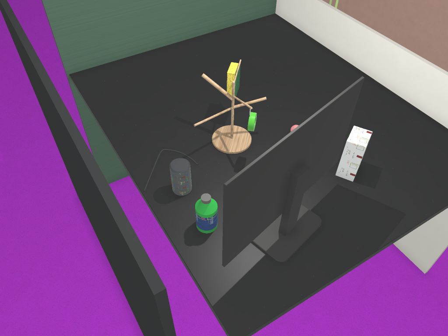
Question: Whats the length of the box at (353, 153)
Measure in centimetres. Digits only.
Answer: 18.5

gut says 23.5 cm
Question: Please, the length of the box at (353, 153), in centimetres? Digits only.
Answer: 18.5

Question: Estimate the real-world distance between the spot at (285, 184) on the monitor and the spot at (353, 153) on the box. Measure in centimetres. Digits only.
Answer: 37.2

